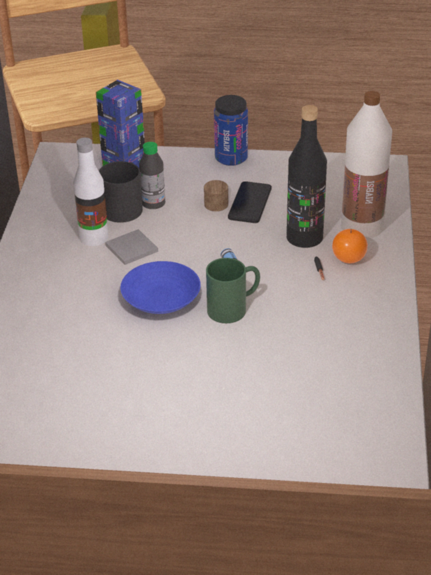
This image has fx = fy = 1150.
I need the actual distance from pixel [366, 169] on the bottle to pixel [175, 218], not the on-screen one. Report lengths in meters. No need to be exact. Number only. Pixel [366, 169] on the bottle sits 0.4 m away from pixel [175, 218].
0.4
